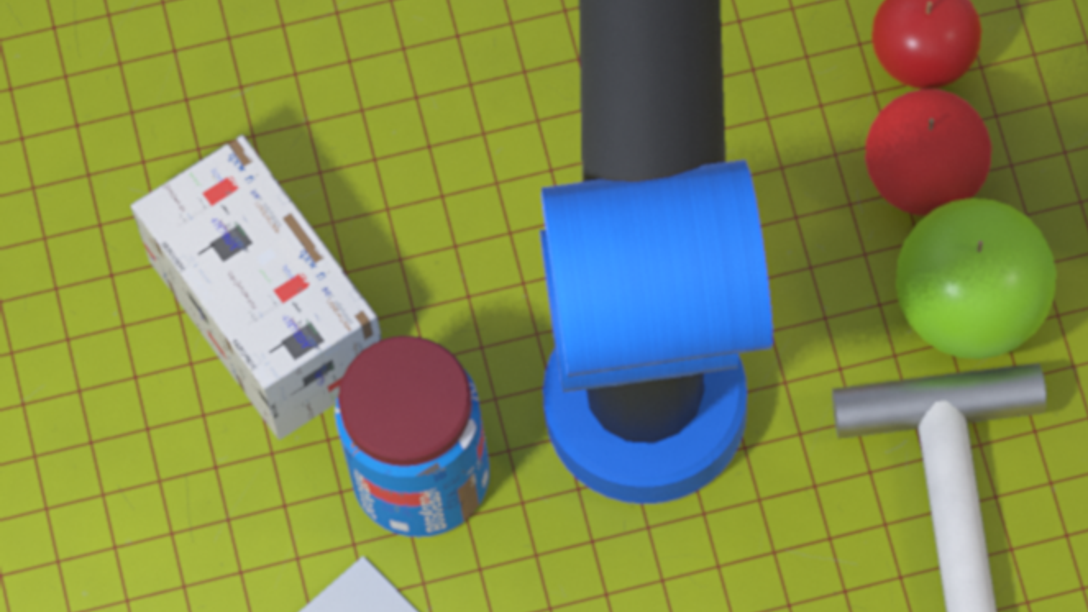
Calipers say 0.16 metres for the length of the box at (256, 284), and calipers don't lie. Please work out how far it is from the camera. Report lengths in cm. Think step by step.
Actual size = 16.0 cm, as given
Endpoints: (180, 174), (337, 392)
Apparent size = sqrt((337 - 180)^2 + (392 - 174)^2) = 269 px
Focal length: about 4310 px
Depth = focal length * actual size / apparent size = 4310 * 16.0 / 269 = 256.4 cm
